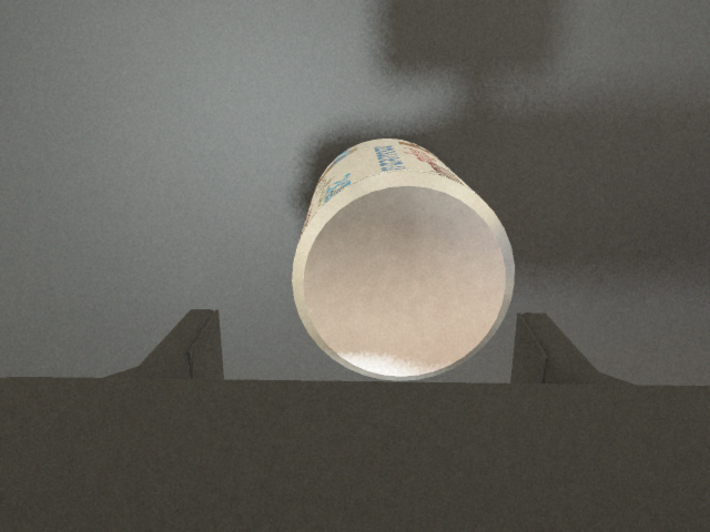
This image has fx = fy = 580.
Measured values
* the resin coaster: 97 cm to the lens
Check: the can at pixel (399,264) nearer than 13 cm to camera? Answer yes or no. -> No.
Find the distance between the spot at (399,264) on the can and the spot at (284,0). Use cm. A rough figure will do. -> 15 cm.
